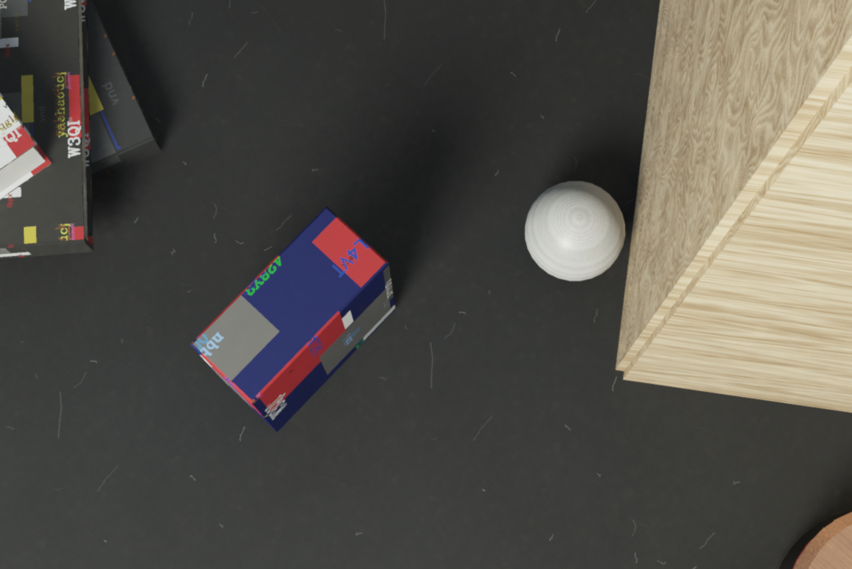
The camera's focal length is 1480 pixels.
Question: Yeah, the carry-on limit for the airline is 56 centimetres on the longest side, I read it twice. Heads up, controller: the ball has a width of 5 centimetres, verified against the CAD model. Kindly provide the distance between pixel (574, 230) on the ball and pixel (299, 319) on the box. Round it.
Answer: approx. 15 centimetres

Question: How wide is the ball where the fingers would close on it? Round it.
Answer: 5 centimetres

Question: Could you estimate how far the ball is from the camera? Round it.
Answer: approx. 74 centimetres

